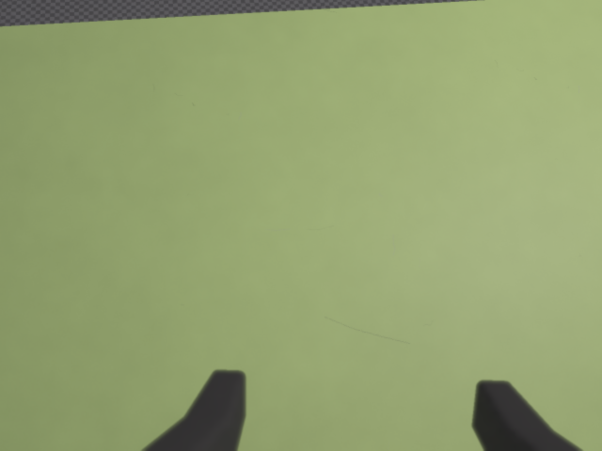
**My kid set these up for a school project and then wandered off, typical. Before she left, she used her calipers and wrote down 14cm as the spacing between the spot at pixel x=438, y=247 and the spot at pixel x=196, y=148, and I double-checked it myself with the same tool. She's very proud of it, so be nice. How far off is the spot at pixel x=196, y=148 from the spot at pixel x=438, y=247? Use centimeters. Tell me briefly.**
14cm

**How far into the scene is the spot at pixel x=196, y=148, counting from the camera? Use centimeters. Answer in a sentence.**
It's 27.3cm away.

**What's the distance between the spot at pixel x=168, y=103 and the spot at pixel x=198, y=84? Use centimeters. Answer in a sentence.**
I get 2.1cm.

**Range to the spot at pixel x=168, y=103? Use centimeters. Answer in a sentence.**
The depth is 28.3cm.

